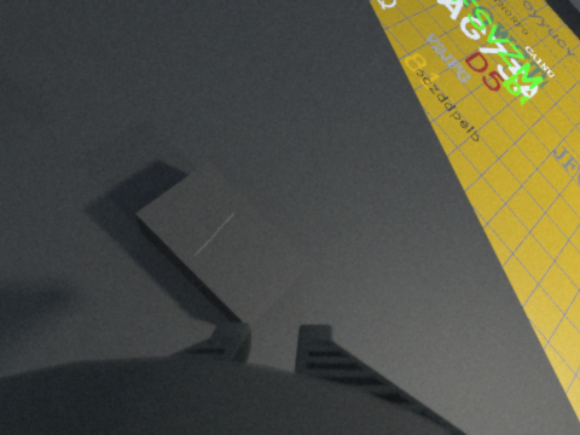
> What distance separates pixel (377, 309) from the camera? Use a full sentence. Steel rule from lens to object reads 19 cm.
The depth of pixel (377, 309) is 19 cm.
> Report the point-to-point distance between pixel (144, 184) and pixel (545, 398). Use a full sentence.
The Euclidean distance from pixel (144, 184) to pixel (545, 398) measures 23.8 cm.
